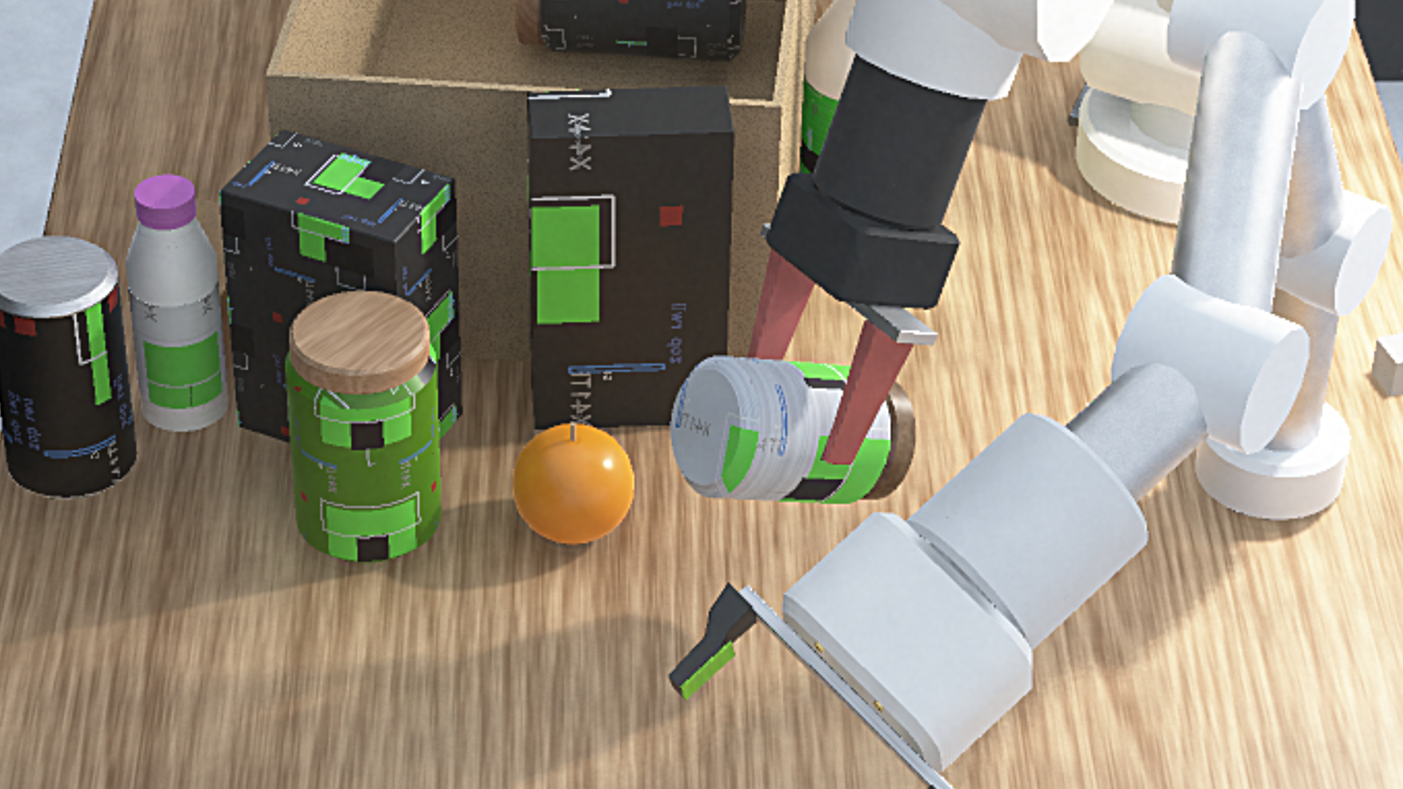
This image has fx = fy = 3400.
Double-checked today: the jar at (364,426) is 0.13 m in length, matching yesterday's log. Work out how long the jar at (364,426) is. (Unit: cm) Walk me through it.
Real size = 13.0 cm, as given
So the length is 13.0 cm.
